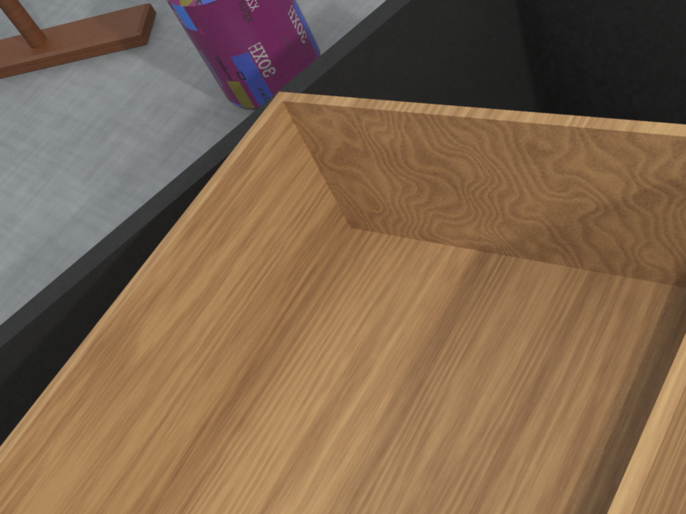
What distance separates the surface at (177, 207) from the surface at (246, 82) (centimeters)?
approx. 19.3 cm
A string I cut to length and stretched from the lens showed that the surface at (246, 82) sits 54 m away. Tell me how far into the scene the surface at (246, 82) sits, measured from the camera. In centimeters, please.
About 53.8 cm, going by the photo. Is 54 m a typo?
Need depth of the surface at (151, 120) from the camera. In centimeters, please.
approx. 59 cm
